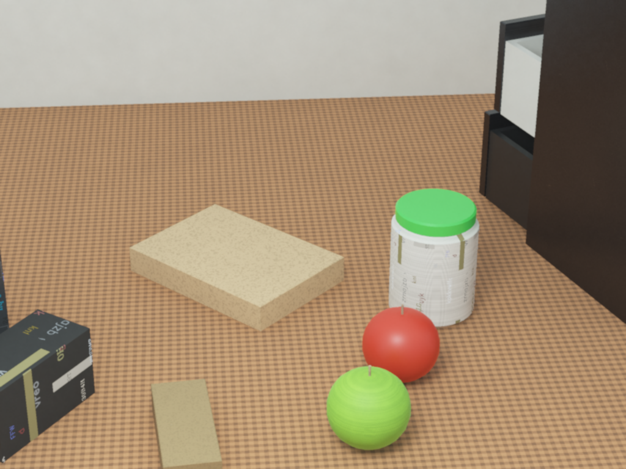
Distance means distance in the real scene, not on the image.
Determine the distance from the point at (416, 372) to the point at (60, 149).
approx. 0.69 meters
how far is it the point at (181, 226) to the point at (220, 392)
approx. 0.29 meters
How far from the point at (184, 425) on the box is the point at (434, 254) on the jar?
approx. 0.32 meters
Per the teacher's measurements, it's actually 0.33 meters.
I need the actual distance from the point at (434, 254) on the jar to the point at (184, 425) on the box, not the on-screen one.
0.33 meters
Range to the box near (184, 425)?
approx. 1.34 meters
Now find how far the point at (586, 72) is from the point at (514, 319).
approx. 0.27 meters
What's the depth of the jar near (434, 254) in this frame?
approx. 1.5 meters
